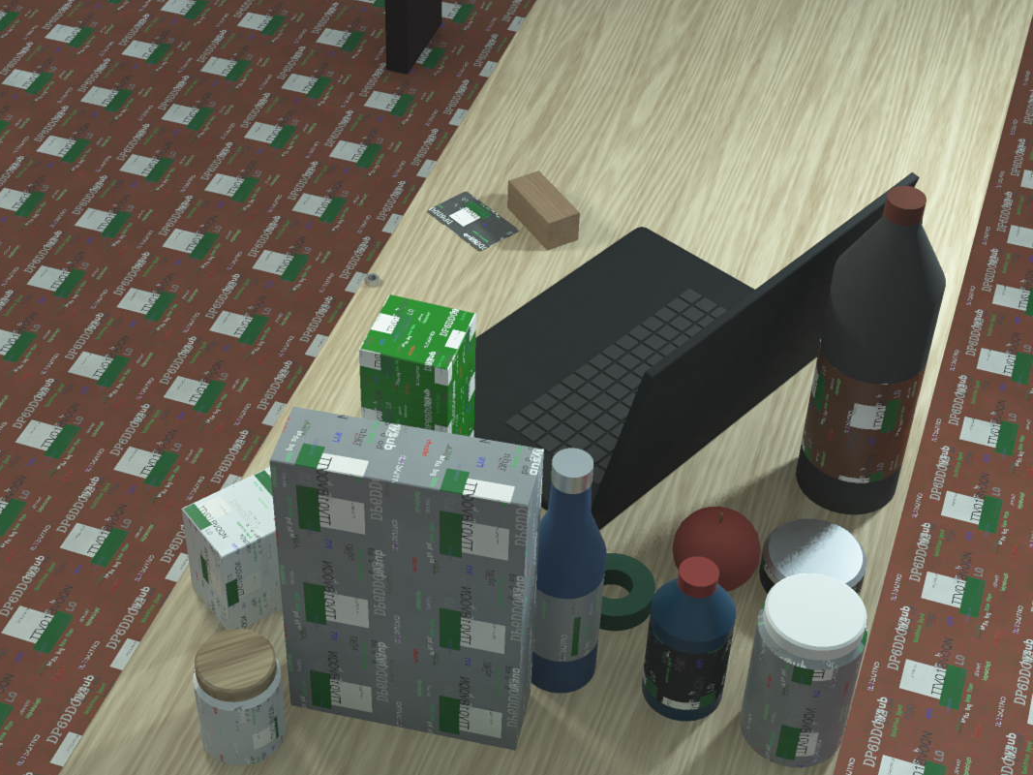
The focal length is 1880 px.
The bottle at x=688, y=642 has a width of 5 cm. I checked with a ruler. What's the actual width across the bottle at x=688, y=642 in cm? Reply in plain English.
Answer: 5 cm wide.
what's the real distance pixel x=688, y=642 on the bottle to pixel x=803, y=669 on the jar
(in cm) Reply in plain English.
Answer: It comes to 7 cm.
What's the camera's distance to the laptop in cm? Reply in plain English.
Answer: 144 cm from the camera.
